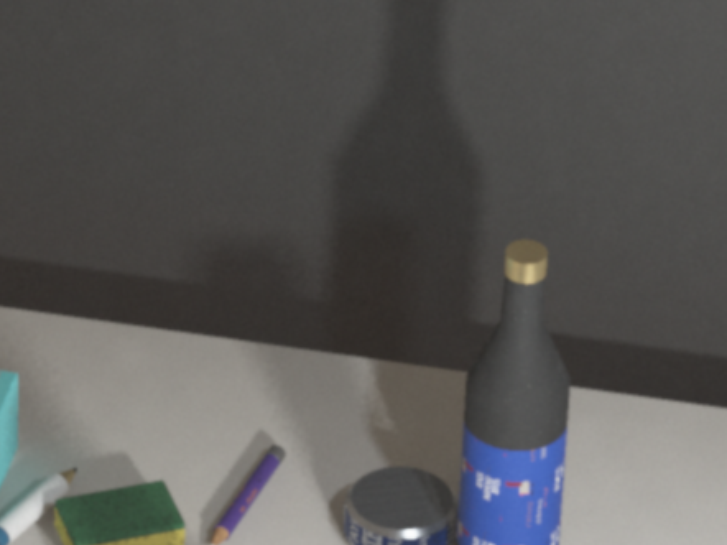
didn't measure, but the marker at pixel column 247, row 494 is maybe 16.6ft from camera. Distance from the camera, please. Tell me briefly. The depth is 14.7ft.
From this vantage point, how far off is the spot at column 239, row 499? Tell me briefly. It's roughly 14.7ft from the lens.
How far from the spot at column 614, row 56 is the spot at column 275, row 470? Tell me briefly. They're about 1.4ft apart.
